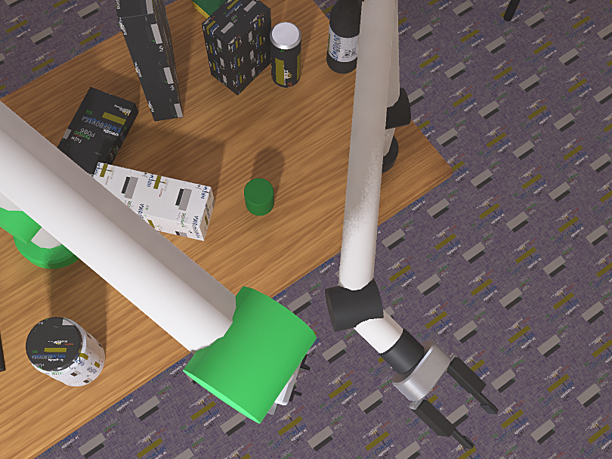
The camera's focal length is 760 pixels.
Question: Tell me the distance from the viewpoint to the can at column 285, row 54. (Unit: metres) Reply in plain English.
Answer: Approximately 1.28 meters.

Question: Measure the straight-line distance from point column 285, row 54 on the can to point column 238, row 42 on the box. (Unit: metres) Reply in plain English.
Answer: Estimated: 0.09 meters.

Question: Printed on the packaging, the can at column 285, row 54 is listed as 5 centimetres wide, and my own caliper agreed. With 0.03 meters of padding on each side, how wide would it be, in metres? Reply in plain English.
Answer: That would be 0.11 meters.

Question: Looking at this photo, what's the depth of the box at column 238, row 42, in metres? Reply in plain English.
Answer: That's 1.24 meters.

